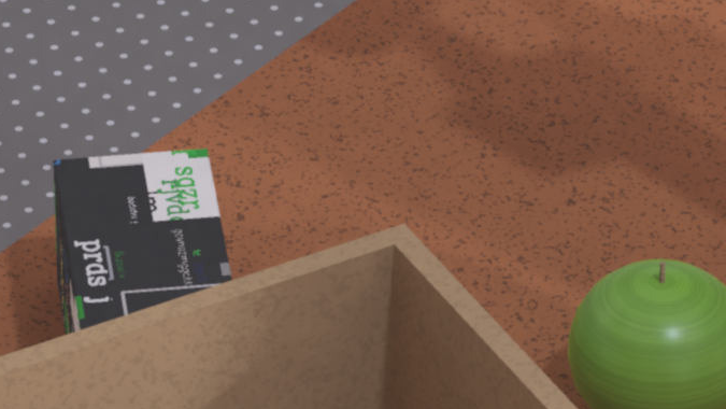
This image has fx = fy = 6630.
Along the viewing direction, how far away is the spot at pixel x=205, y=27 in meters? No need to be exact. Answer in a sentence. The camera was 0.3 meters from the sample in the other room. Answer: It's about 4.4 meters away.
